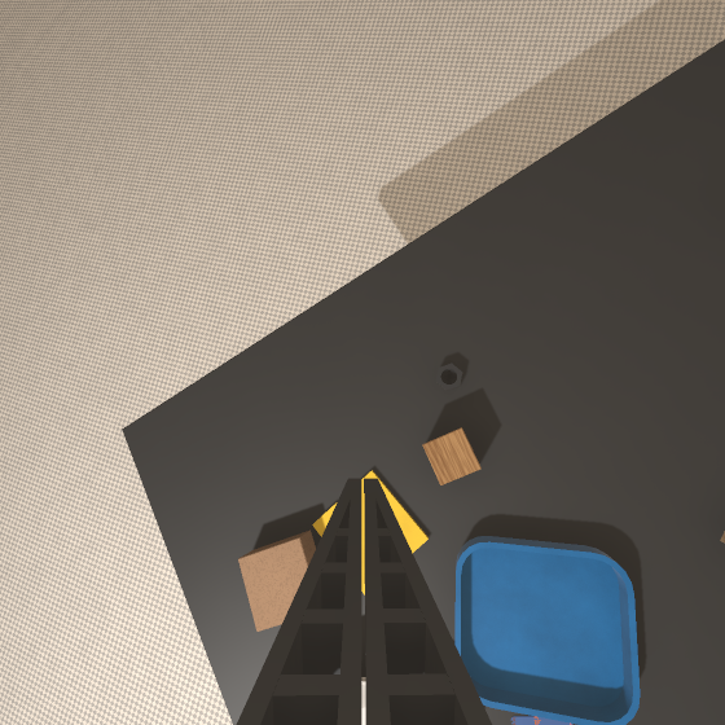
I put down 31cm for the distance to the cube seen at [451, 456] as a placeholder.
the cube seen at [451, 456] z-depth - 39cm
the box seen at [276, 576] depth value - 42cm
